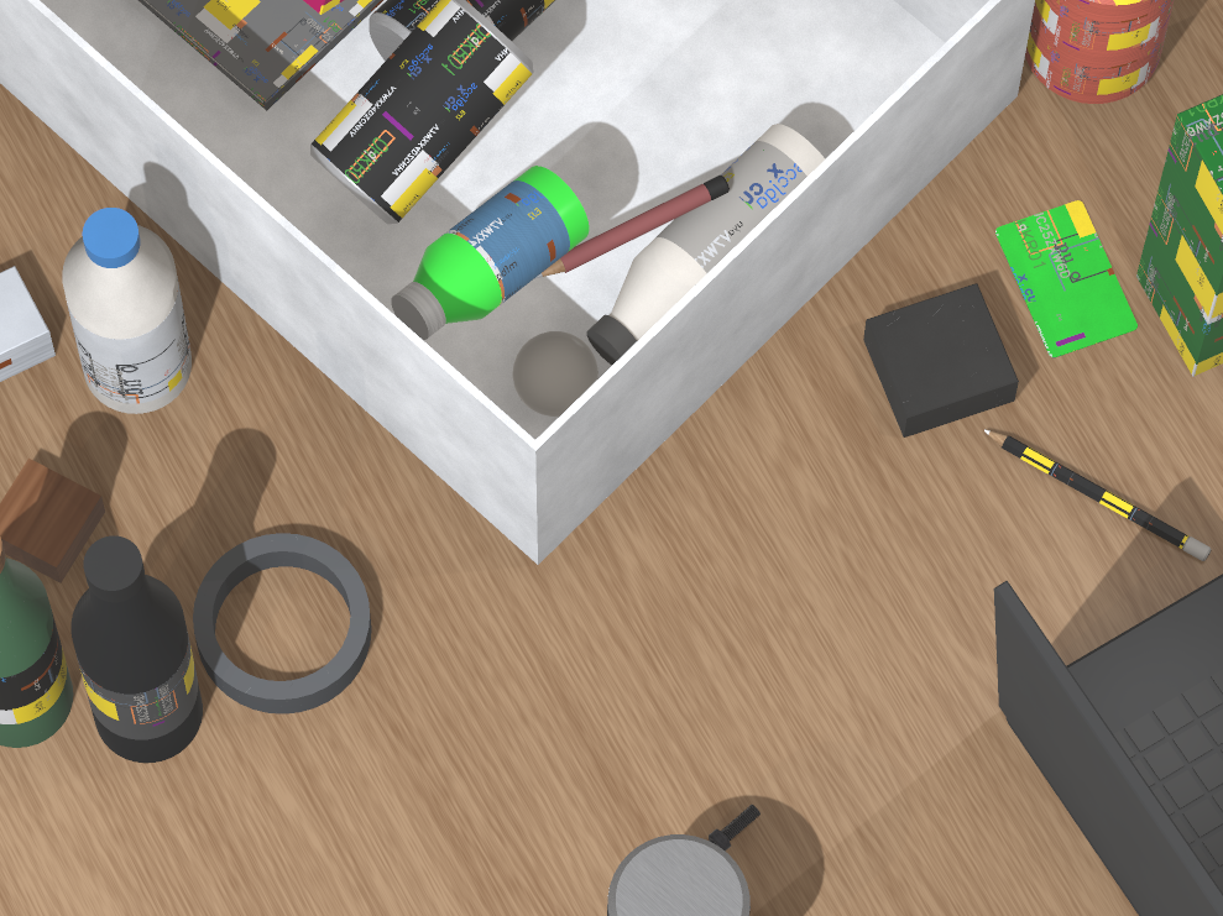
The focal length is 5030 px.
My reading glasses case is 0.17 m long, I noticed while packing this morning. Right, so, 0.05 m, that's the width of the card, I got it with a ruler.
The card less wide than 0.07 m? yes
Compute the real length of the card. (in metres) 0.08 m
